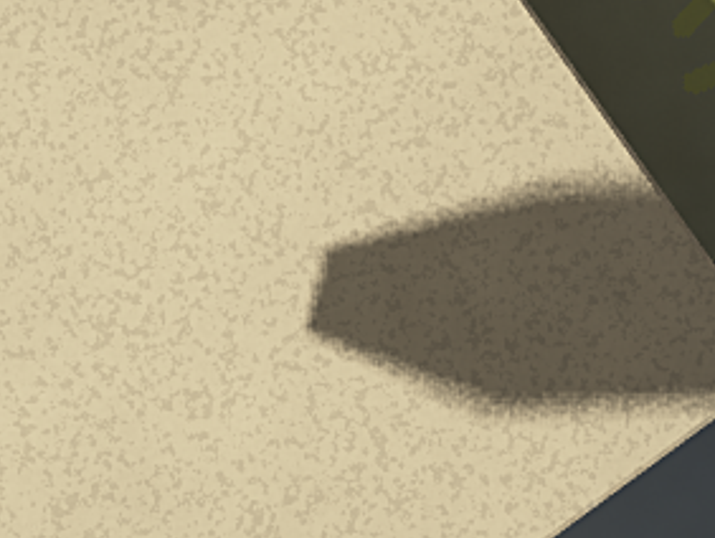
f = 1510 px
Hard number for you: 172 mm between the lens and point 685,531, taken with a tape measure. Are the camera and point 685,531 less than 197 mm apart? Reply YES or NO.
YES
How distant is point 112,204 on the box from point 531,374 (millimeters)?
I get 43 mm.
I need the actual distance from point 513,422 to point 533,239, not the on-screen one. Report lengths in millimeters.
17 mm
